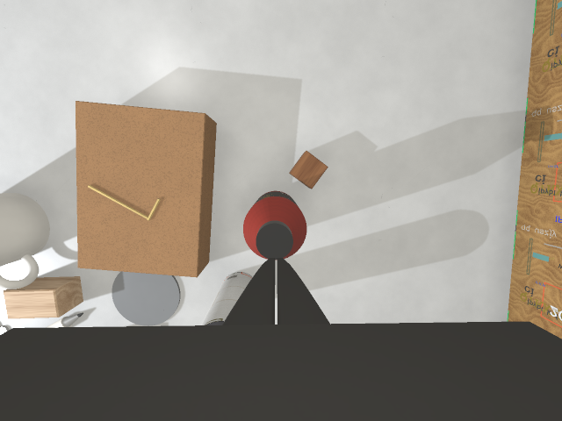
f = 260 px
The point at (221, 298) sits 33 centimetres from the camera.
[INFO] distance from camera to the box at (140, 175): 33.5 centimetres
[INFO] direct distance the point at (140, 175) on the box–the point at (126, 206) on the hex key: 4.4 centimetres
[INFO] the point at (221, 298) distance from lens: 33 centimetres
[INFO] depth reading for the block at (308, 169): 36.2 centimetres
